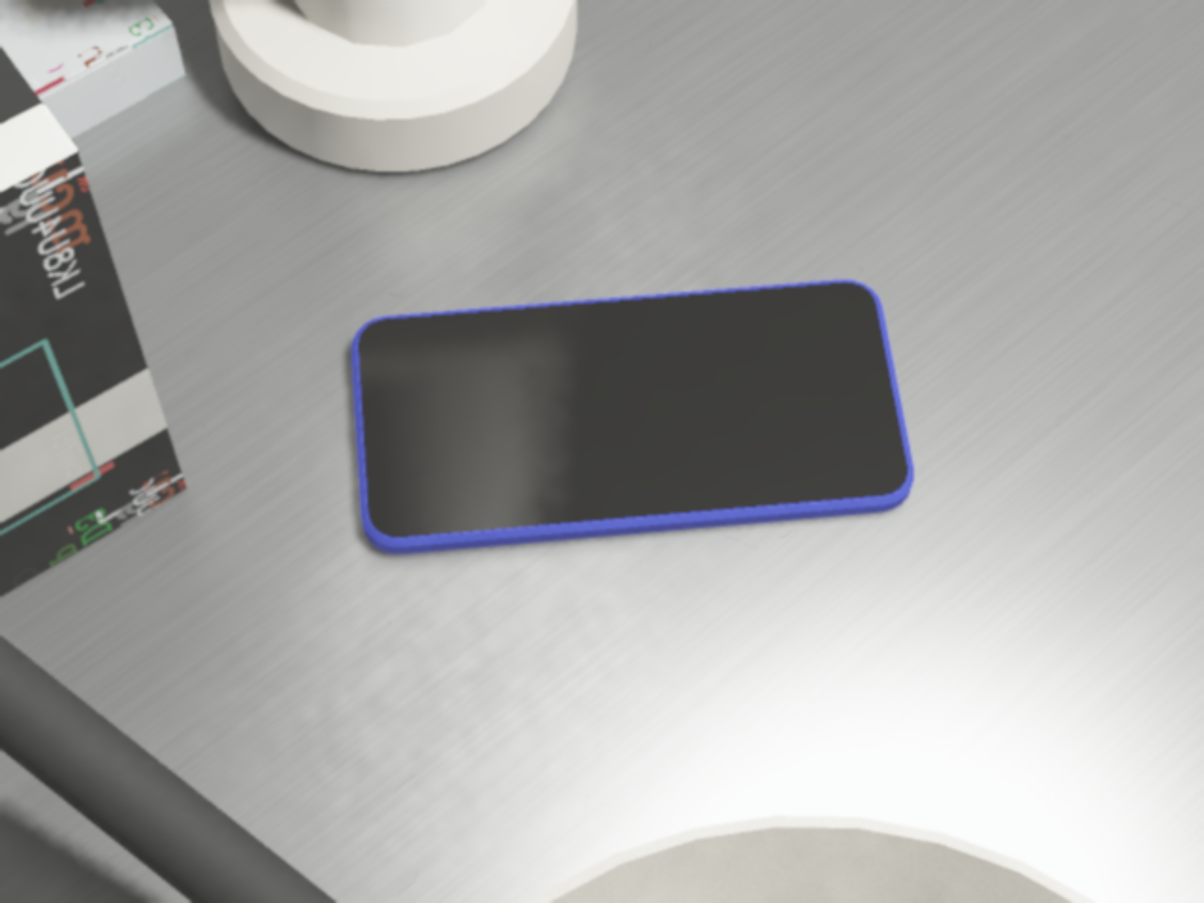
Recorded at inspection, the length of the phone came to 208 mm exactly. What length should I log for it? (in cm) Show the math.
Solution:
True size ≈ 20.8 cm (your figure)
No estimate is needed, so the answer is 20.8 cm.
